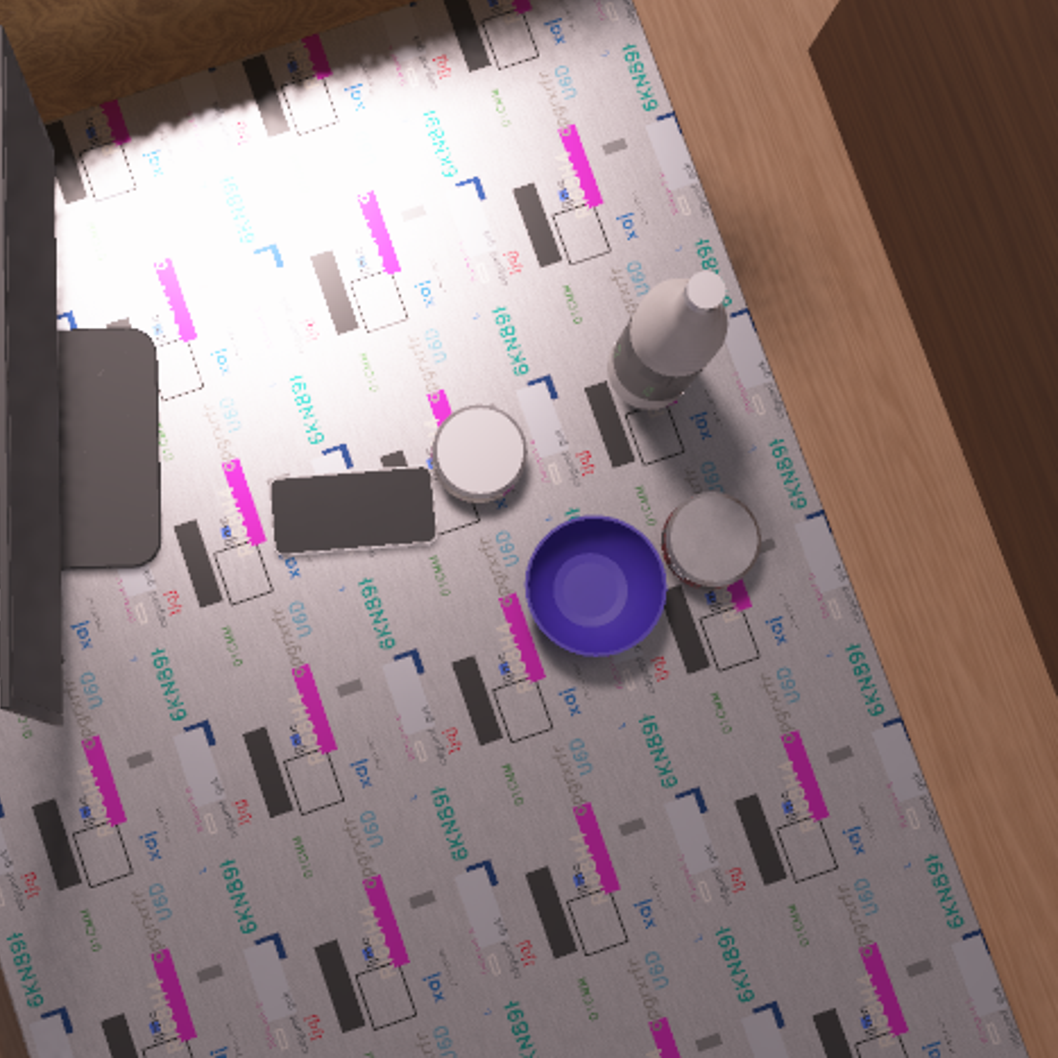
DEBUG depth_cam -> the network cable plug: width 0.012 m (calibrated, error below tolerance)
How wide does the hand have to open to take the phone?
Just about 0.07 m.
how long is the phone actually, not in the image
I make the phone about 0.15 m.
